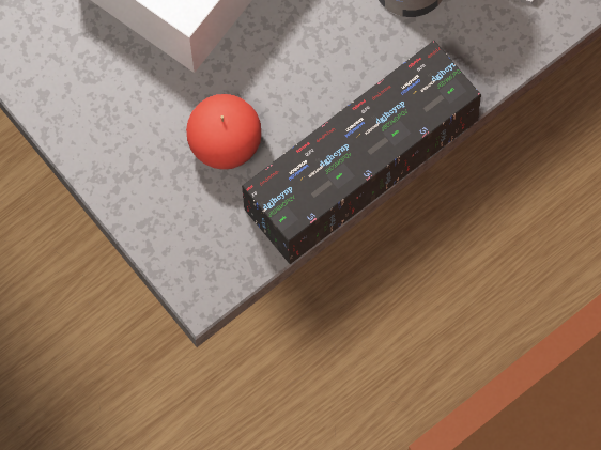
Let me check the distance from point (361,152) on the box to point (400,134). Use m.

0.04 m

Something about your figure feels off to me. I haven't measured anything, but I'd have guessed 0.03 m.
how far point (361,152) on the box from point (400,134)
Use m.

0.04 m

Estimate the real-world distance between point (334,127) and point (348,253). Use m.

0.73 m

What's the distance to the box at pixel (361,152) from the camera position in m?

2.74 m

